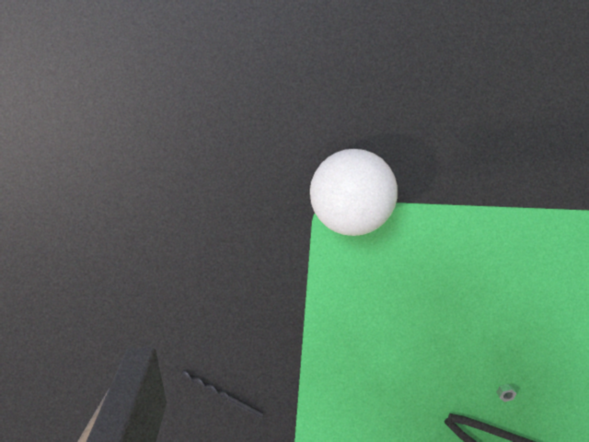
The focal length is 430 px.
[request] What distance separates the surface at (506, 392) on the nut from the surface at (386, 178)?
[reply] 18.6 centimetres
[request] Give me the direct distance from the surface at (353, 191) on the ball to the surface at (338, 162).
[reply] 1.6 centimetres
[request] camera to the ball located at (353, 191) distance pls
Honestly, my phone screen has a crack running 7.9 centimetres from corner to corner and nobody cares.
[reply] 18.1 centimetres
